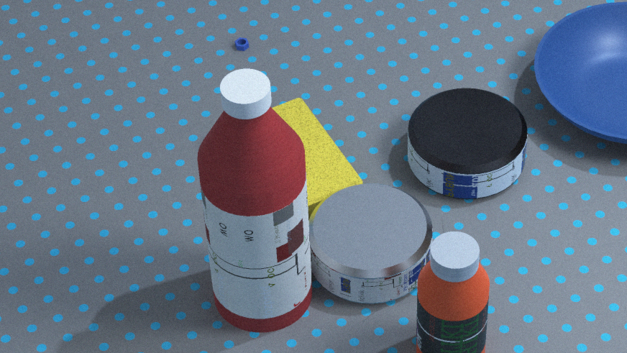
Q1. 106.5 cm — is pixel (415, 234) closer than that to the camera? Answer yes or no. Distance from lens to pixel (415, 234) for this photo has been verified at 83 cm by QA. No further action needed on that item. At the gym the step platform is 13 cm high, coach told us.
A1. Yes

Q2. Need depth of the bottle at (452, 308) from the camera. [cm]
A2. 76.3 cm from the camera.

